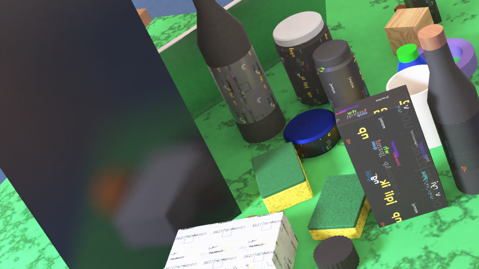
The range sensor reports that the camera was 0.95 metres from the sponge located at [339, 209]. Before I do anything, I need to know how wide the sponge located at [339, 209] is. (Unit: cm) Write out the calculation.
Distance from the camera ≈ 95.0 cm (your figure)
Opposite edges: (317, 201), (366, 217)
Size in pixels = √((366 − 317)² + (217 − 201)²) = 52 px
Focal length ≈ 900 px
Real size = distance from the camera × size in pixels ÷ focal length = 95.0 × 52 ÷ 900 = 5.5 cm
